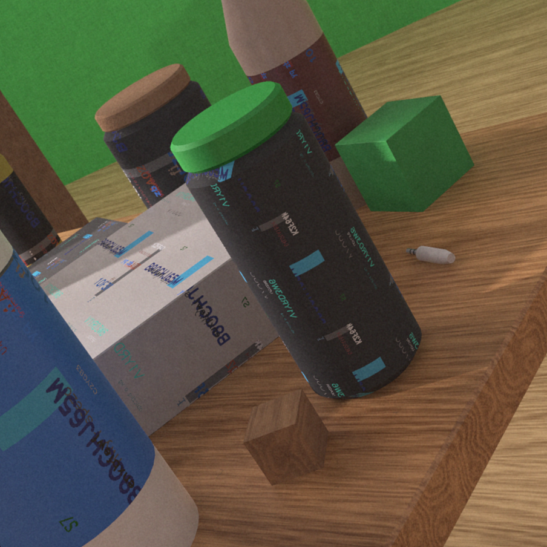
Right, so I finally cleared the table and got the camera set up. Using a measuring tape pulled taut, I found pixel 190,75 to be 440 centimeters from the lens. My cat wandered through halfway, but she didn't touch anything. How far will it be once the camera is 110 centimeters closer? 330 centimeters
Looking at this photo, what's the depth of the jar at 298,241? 46.5 centimeters
